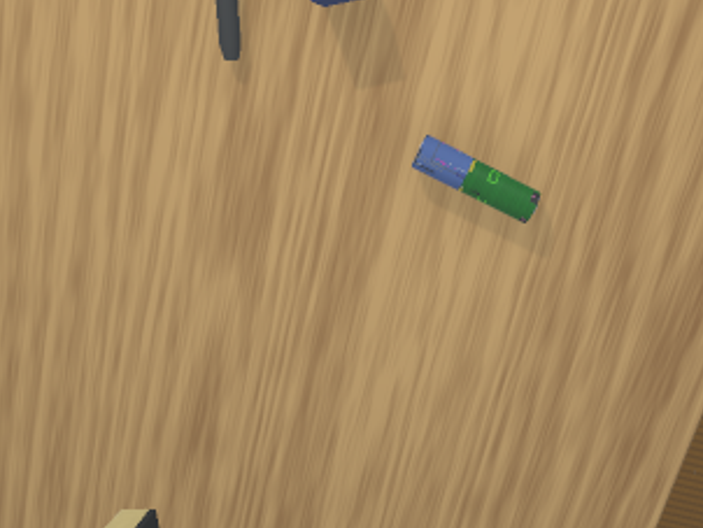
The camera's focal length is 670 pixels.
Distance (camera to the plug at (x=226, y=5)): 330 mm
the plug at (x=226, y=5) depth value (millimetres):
330
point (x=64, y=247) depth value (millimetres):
391
